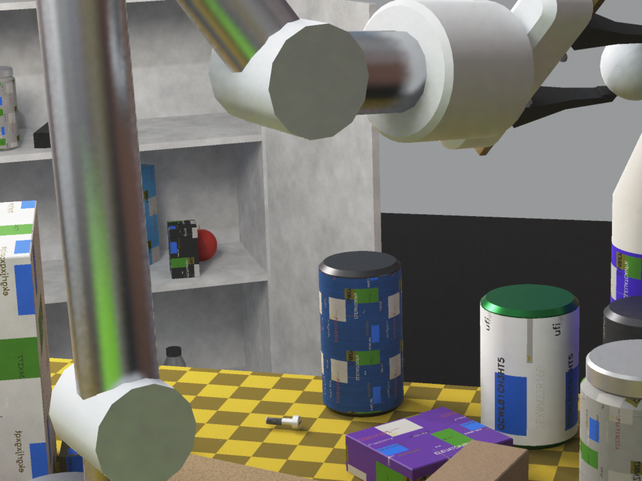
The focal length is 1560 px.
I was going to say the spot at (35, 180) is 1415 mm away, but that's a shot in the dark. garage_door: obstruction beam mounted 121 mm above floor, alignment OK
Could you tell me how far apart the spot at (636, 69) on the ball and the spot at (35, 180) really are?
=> roughly 2333 mm
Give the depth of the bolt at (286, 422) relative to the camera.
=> roughly 1227 mm
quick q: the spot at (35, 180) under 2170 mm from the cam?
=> nope
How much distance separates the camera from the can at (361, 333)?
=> roughly 1227 mm
